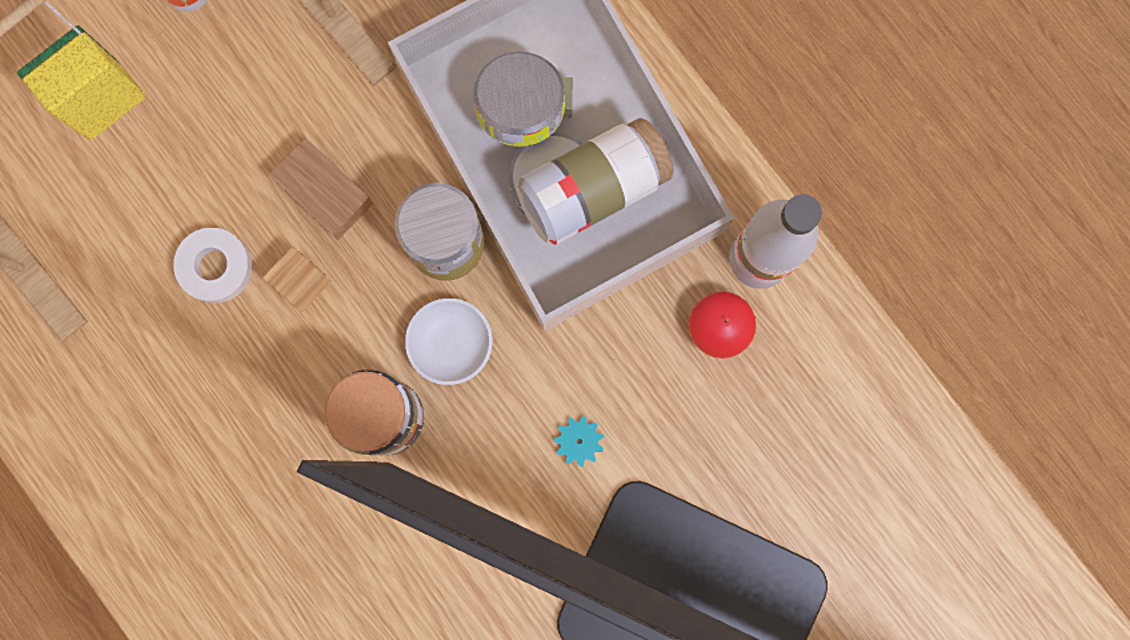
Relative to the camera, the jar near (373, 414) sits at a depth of 44 inches.
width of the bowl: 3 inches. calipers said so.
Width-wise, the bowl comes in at 3 inches.
